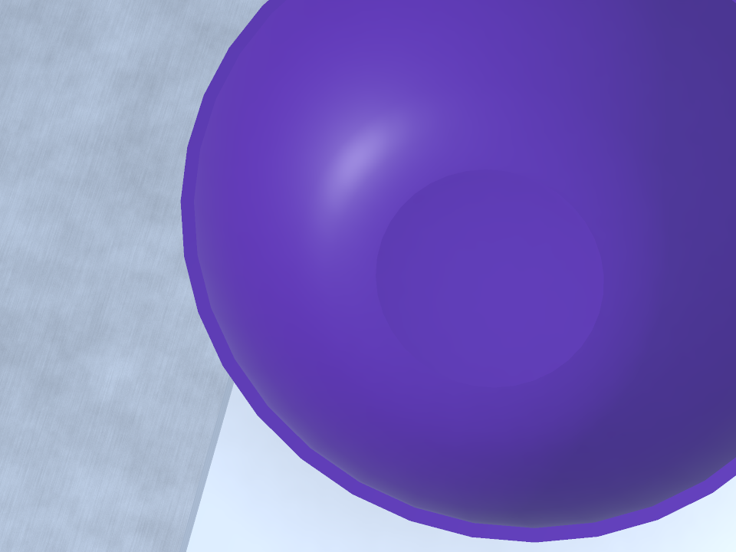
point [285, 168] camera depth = 351 millimetres
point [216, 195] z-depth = 324 millimetres
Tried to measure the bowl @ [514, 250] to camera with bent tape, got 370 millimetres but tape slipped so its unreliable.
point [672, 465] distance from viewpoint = 316 millimetres
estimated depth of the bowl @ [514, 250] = 367 millimetres
